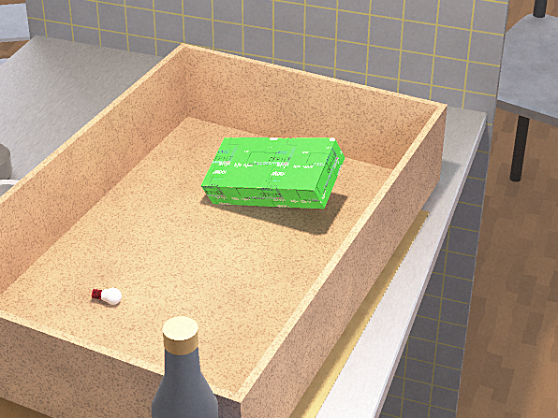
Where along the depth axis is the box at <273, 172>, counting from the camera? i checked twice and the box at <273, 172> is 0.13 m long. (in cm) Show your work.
True size = 13.0 cm (from the question)
Opposite edges: (208, 169), (337, 174)
Size in the image = √((337 - 208)² + (174 - 169)²) = 129 px
Focal length ≈ 1140 px
Depth = focal length × true size / size in the image = 1140 × 13.0 / 129 = 114.9 cm
